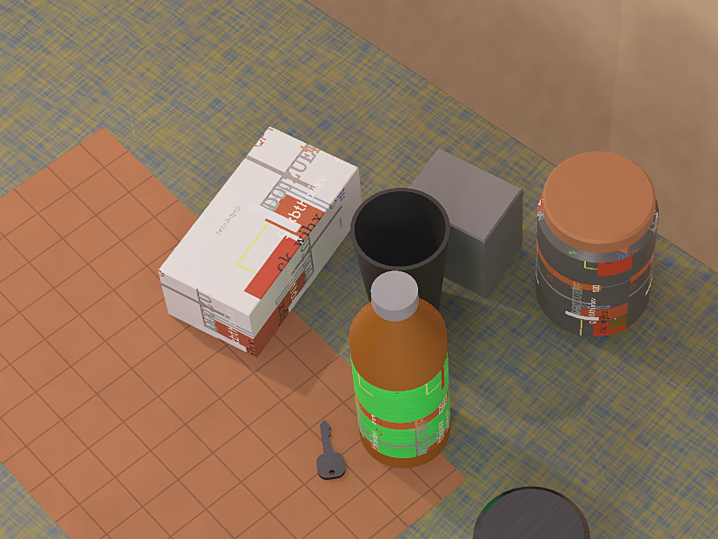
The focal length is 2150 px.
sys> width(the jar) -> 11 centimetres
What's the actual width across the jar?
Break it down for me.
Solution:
Physical span = 11.0 cm (your figure)
There's nothing to calculate: the width is 11.0 cm.
